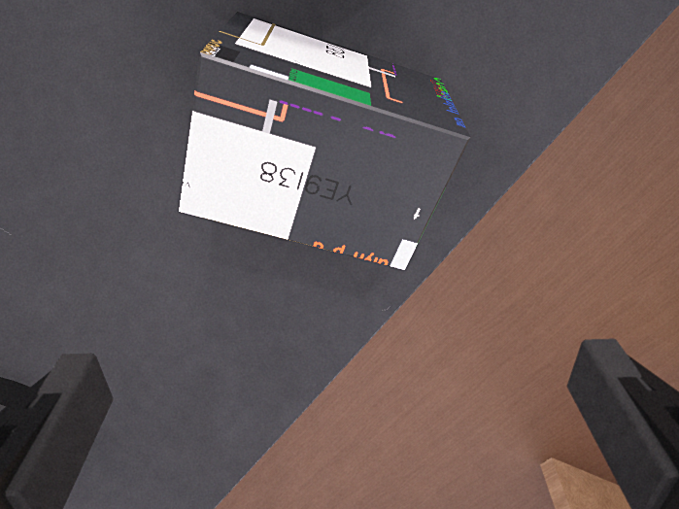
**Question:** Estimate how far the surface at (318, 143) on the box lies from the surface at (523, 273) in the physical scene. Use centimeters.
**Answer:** ~108.6 cm

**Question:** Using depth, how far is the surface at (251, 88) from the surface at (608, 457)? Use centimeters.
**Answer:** ~11.9 cm

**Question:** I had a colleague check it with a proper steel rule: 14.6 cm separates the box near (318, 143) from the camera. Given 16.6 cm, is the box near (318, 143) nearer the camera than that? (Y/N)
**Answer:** Y

